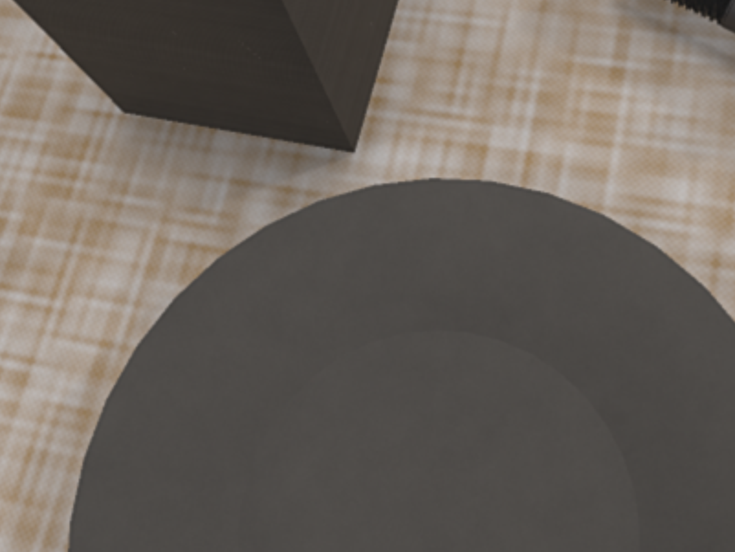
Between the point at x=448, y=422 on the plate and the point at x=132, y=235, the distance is 4.6 in.
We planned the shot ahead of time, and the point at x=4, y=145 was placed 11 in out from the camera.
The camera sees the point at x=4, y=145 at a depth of 11 in.
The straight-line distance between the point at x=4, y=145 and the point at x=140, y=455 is 4.8 in.
